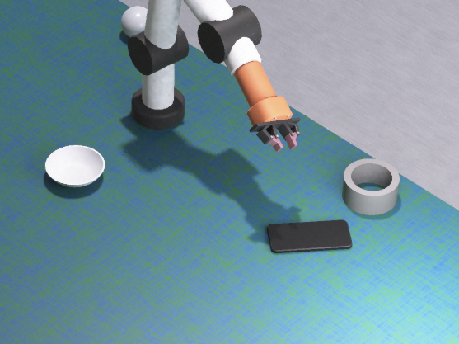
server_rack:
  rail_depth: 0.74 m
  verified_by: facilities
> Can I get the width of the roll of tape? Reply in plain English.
The roll of tape measures 0.1 m across.
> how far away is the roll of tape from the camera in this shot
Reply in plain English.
Seen from the camera, the roll of tape lies at a depth of 3.33 m.
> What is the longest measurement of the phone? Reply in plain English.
The true length of the phone, not its pixel size, is 0.15 m.
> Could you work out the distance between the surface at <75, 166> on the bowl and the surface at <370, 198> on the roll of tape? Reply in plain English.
The vector from the surface at <75, 166> on the bowl to the surface at <370, 198> on the roll of tape has a length of 0.56 m.
